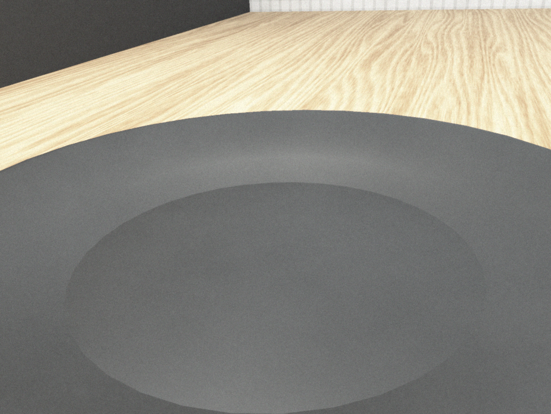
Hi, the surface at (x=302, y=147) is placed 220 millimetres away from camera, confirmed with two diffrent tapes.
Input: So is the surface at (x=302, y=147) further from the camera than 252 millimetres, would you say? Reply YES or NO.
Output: NO
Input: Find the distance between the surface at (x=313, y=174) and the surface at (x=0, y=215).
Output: Straight line: 109 millimetres.
